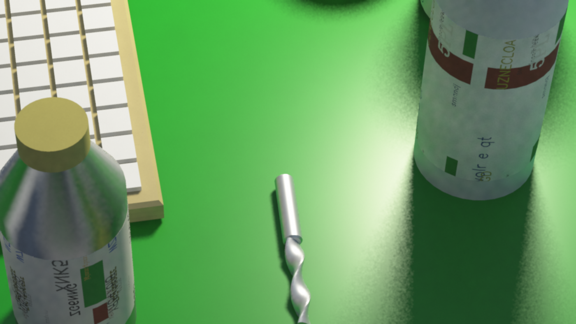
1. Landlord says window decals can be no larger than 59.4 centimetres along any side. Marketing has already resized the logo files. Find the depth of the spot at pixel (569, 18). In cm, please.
Approximately 88.7 centimetres.
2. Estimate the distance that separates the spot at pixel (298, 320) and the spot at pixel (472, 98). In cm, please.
Approximately 13.2 centimetres.
